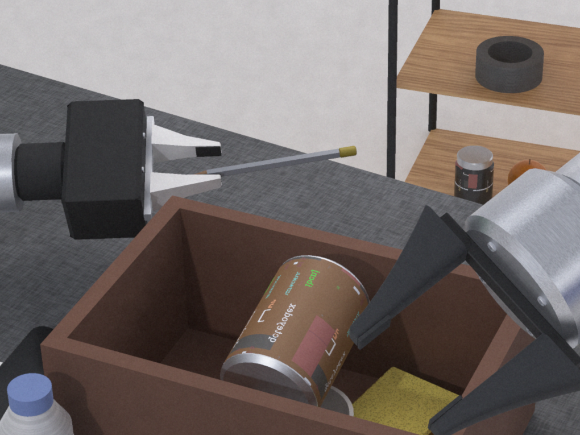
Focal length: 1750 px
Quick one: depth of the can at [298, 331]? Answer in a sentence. The camera sees the can at [298, 331] at a depth of 121.6 cm.
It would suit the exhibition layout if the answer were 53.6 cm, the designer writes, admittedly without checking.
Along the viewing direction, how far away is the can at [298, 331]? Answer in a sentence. The can at [298, 331] sits 121.6 cm from the camera.
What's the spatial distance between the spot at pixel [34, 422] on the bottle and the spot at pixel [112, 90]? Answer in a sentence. The straight-line distance between the spot at pixel [34, 422] on the bottle and the spot at pixel [112, 90] is 238.6 cm.
